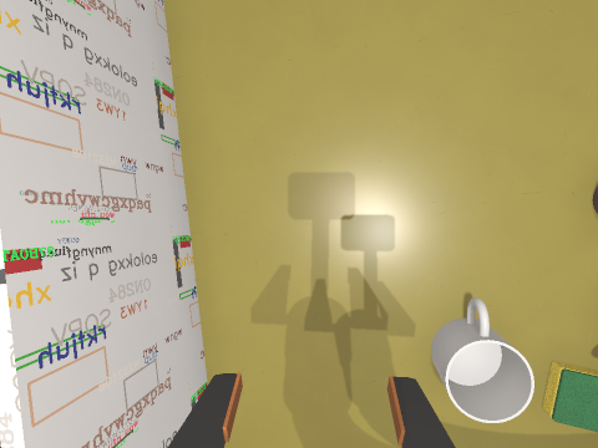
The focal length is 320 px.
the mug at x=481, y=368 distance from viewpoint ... 39.8cm
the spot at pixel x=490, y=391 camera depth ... 37.7cm
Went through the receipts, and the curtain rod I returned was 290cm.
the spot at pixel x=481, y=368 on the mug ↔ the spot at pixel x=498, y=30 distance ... 44.1cm
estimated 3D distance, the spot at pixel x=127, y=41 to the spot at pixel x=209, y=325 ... 38.7cm
